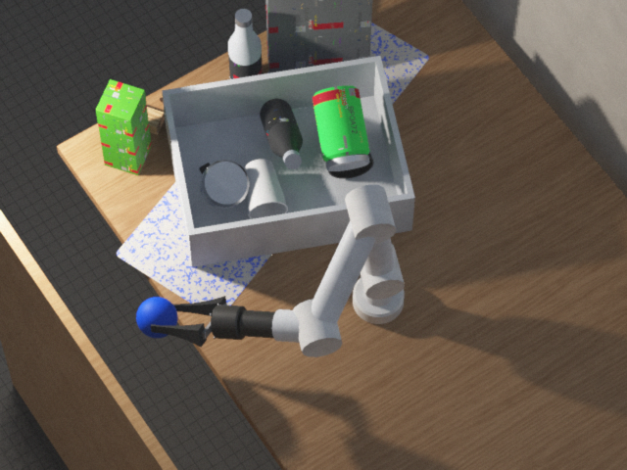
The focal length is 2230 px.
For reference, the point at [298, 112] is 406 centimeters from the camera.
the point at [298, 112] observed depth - 406 centimeters
